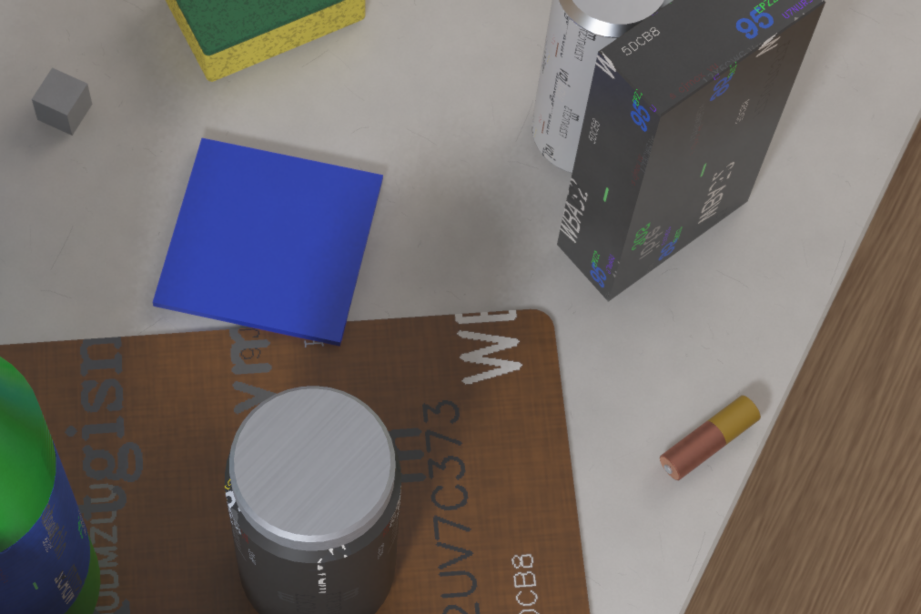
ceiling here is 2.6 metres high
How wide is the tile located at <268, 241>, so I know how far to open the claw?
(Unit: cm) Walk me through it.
Depth ≈ 97.4 cm
Edge pixels: (176, 221), (361, 260)
Size in pixels = √((361 − 176)² + (260 − 221)²) = 189 px
Focal length ≈ 2010 px
True size = depth × size in pixels ÷ focal length = 97.4 × 189 ÷ 2010 = 9.2 cm
